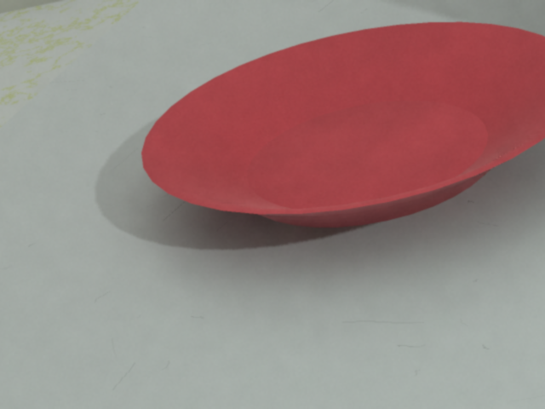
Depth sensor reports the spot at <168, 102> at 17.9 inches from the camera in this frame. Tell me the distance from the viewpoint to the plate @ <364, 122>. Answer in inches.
Depth: 15.4 inches.

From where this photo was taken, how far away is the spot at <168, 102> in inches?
You said it's 17.9 inches.

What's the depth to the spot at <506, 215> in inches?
12.8 inches from the camera.

